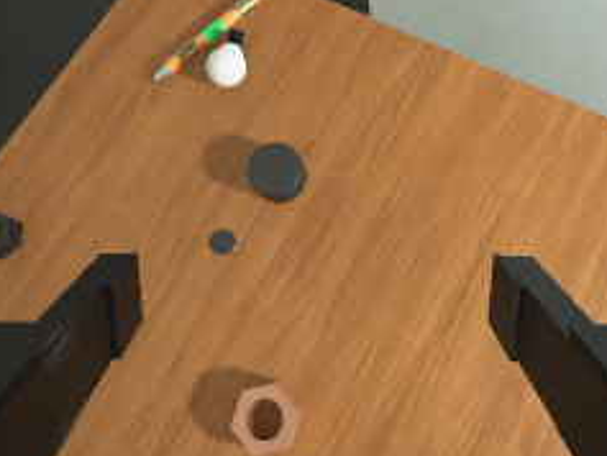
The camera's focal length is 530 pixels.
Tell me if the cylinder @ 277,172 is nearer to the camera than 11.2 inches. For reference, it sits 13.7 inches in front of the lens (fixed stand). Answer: Nope.
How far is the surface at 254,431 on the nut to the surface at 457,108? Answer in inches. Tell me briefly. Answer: I get 9.7 inches.
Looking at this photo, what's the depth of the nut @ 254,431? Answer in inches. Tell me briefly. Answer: That's 13.1 inches.
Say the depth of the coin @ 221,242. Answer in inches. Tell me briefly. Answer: That's 14.4 inches.
